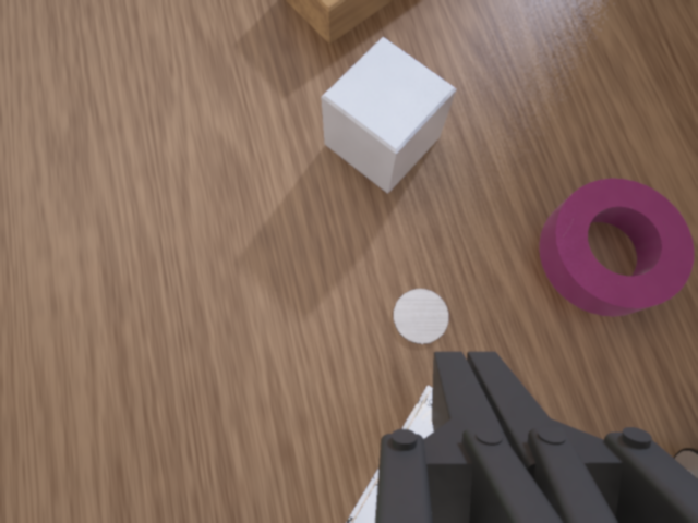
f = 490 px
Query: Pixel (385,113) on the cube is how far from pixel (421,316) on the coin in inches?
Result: 3.5
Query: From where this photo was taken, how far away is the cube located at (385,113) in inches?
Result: 8.1
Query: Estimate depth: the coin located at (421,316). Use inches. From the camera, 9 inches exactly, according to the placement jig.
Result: 9
